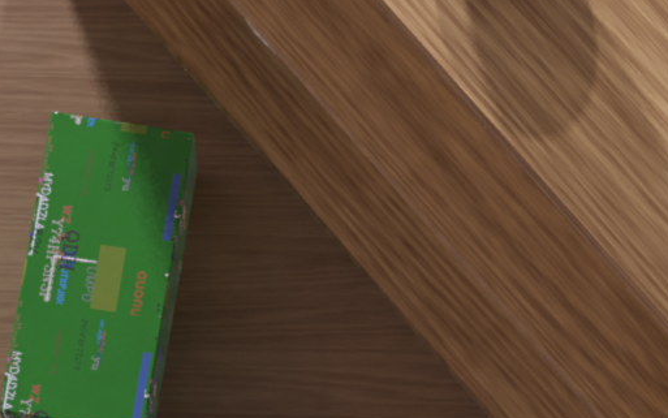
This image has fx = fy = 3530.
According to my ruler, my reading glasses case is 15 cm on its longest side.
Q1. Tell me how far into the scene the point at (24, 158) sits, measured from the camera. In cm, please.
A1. 164 cm

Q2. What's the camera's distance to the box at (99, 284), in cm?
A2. 155 cm

